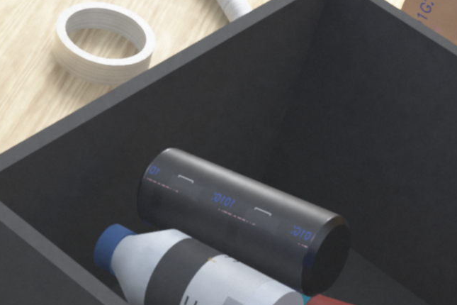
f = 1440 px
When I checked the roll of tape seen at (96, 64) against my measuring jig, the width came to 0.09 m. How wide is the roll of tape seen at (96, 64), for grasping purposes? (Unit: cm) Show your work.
Physical size ≈ 9.0 cm (as stated)
There's nothing to calculate: the width is 9.0 cm.
